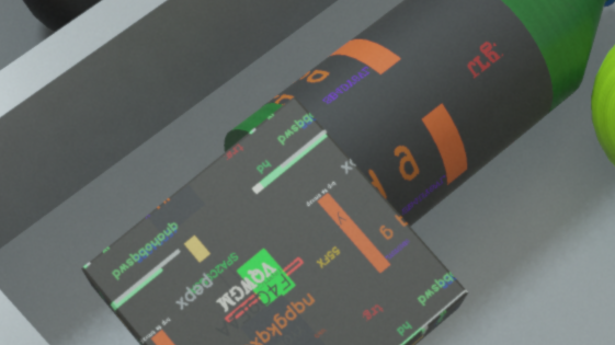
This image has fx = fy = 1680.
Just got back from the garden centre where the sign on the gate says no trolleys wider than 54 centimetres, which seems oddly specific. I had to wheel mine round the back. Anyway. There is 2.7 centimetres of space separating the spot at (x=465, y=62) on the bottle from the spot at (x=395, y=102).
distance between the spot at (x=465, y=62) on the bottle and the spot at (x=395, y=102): 2.7 centimetres.
